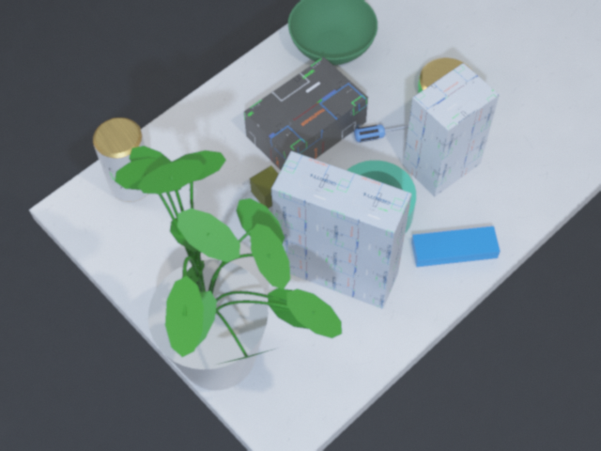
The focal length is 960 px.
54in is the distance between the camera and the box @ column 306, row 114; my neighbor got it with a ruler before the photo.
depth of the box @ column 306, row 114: 54in
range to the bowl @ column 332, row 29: 60in
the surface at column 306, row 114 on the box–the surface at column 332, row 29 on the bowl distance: 9in
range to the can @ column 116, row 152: 50in
